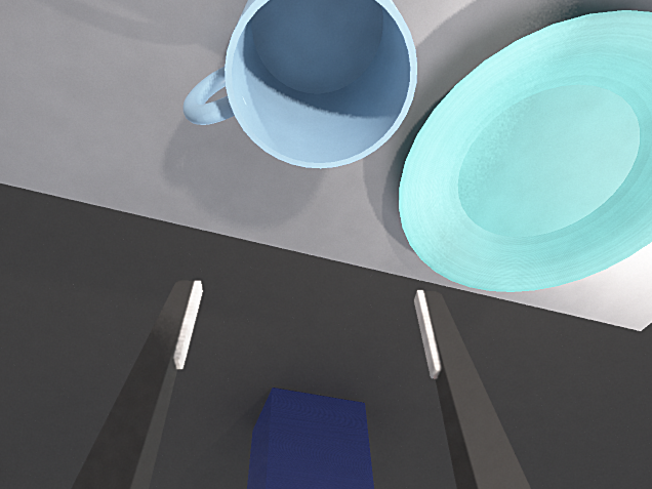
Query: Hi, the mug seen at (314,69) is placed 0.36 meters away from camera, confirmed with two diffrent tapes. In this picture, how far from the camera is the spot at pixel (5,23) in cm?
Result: 33.3 cm
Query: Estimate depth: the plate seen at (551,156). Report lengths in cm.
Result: 42 cm
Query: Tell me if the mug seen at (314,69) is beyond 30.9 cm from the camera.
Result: yes
